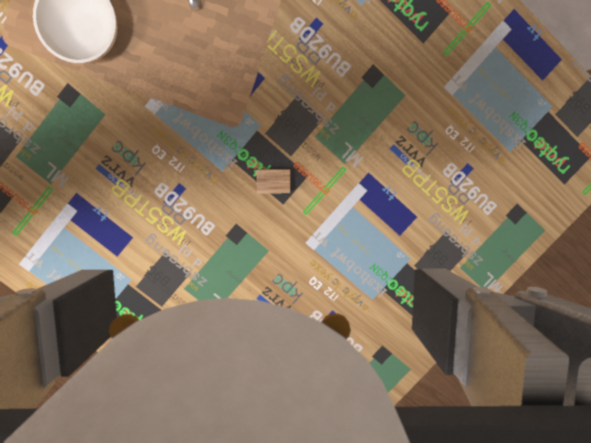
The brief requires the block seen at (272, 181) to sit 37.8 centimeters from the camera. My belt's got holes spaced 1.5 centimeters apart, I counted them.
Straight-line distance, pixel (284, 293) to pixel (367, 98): 26.5 centimeters.
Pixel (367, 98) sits 42.8 centimeters from the camera.
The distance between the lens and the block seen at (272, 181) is 42 centimeters.
